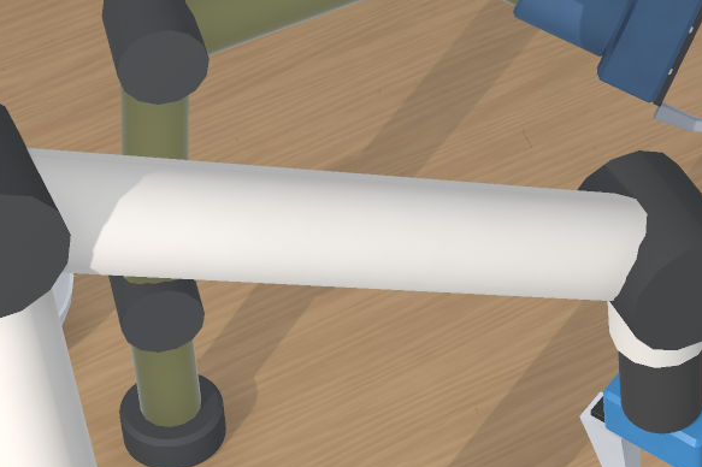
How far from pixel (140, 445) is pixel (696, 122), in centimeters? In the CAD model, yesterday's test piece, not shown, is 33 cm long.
48.3 cm.

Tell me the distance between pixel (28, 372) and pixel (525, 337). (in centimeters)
79.1 cm.

